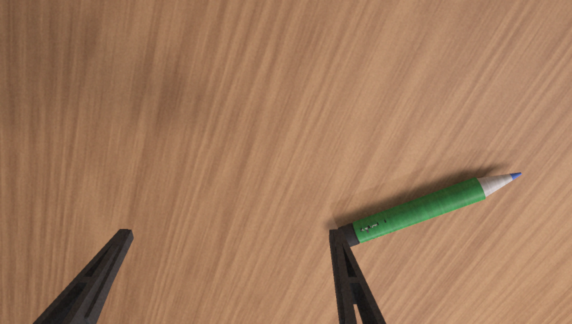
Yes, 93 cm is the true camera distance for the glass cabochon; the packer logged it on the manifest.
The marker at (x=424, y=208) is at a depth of 20 cm.
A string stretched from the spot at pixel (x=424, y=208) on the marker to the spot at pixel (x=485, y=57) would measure 7 cm.
